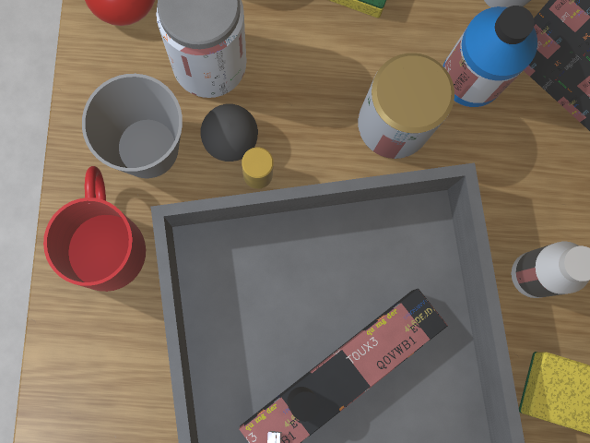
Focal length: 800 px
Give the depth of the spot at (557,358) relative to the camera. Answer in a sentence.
The camera is separated from the spot at (557,358) by 76.2 centimetres.
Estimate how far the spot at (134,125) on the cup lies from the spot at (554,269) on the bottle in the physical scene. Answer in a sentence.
From the spot at (554,269) on the bottle to the spot at (134,125) on the cup it is 42.6 centimetres.
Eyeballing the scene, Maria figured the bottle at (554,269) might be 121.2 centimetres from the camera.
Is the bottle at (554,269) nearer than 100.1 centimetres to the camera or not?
yes
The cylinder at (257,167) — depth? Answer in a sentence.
The scene depth at the cylinder at (257,167) is 75.3 centimetres.
